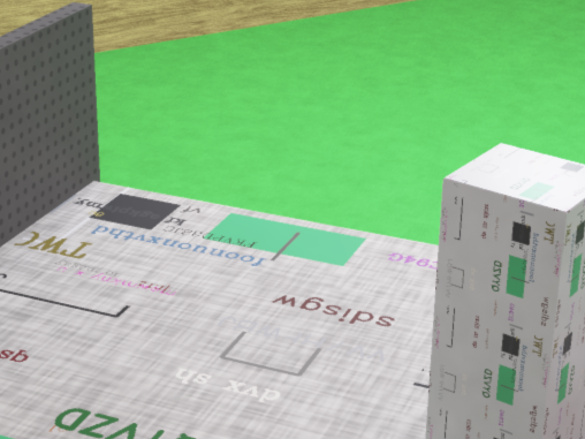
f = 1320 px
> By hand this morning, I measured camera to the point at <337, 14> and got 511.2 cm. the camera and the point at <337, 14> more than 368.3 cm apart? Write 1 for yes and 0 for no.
1
